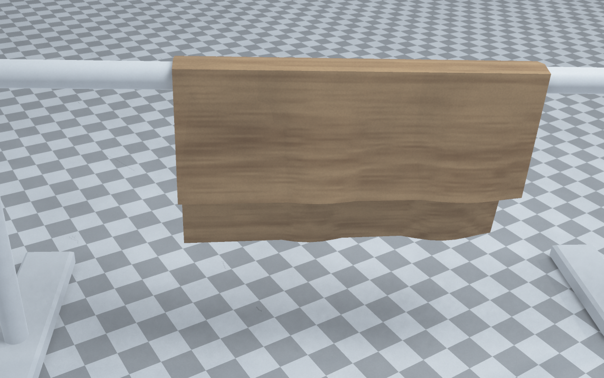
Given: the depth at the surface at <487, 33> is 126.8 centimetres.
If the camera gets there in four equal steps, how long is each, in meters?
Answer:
0.317m.
